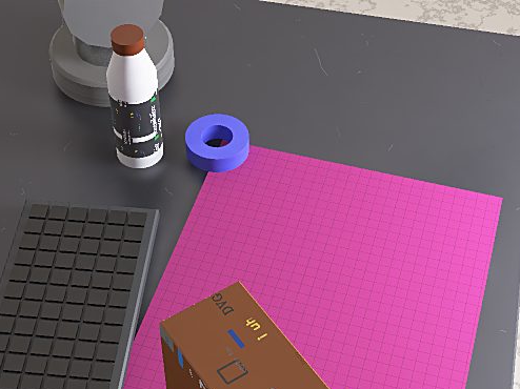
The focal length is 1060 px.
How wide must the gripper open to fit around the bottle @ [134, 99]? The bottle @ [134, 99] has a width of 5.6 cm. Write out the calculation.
Real size = 5.6 cm (as stated)
Answer: 5.6 cm
